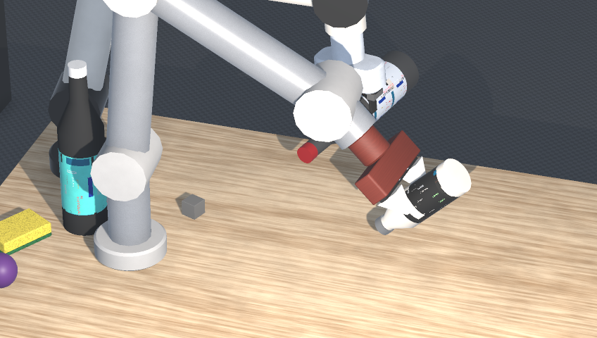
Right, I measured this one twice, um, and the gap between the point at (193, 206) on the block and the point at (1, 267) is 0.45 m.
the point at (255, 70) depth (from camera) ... 3.38 m
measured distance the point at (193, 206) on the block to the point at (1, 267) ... 0.45 m
